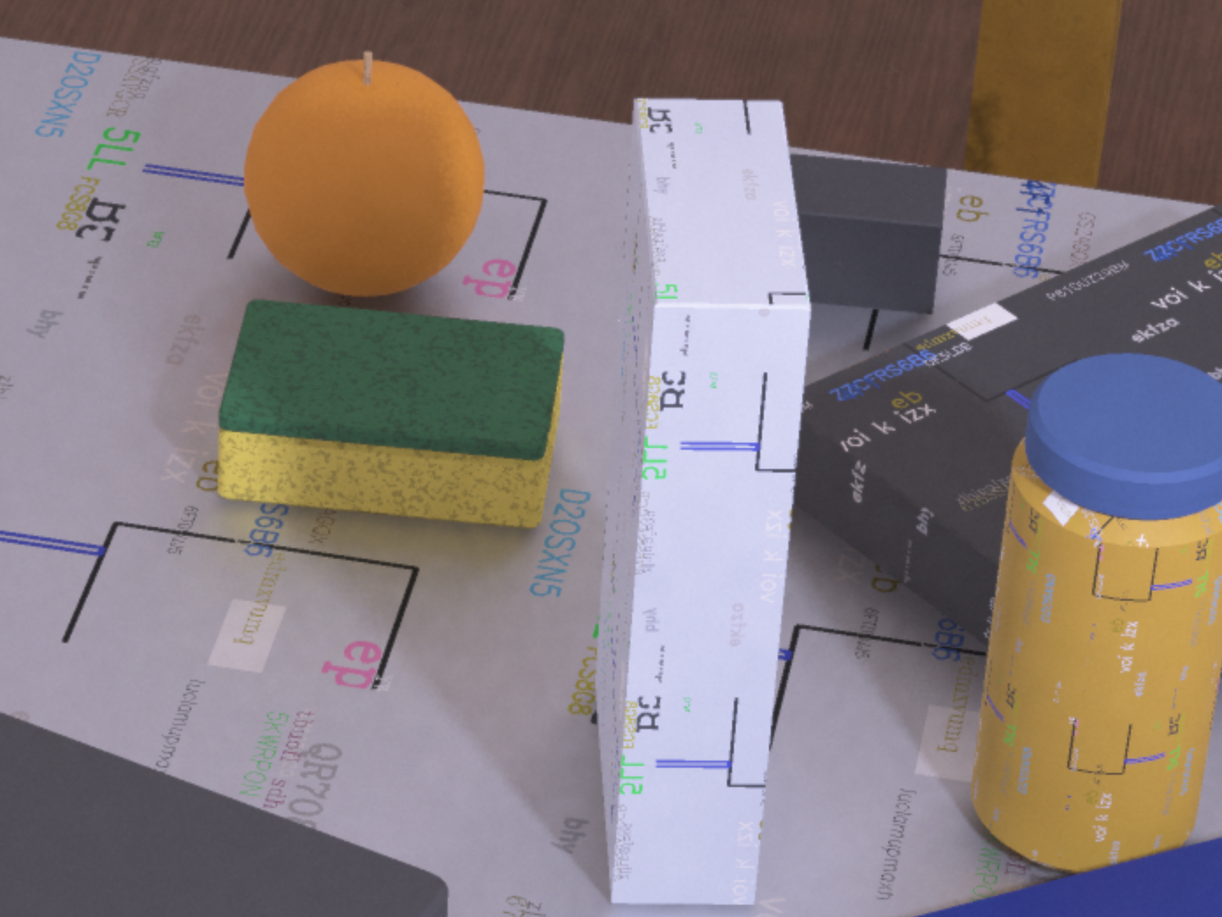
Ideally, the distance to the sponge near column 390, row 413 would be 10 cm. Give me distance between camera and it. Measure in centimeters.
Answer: 146 cm
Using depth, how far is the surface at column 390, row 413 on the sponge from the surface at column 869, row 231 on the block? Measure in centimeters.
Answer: 18 cm
